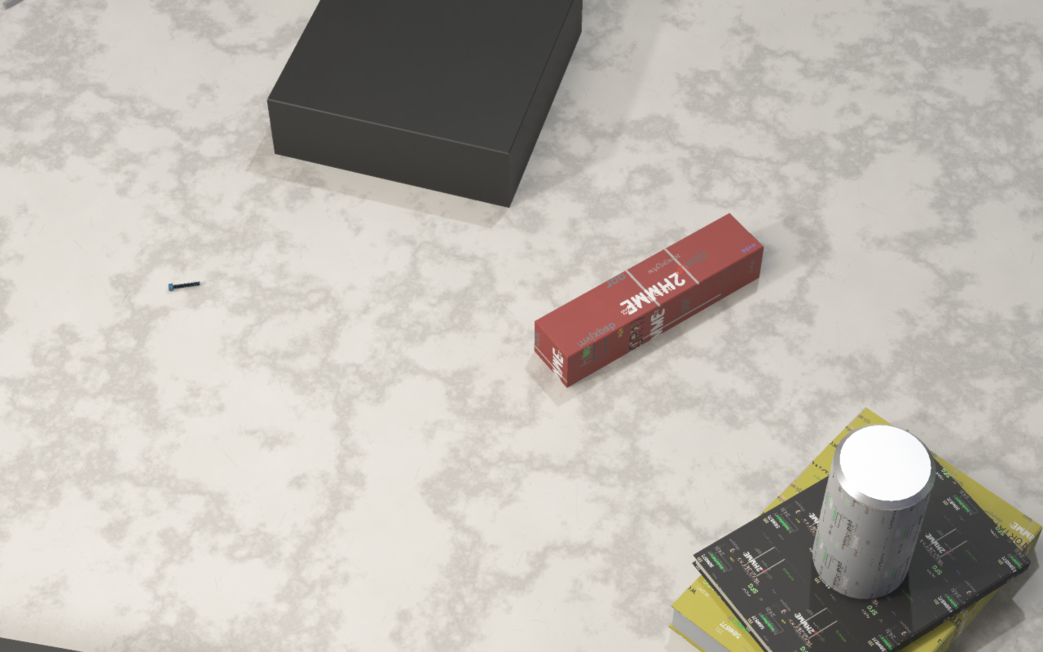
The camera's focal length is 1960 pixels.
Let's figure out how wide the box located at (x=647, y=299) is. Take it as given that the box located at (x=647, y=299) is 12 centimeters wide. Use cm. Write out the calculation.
True size ≈ 12.0 cm (your figure)
Answer: 12.0 cm
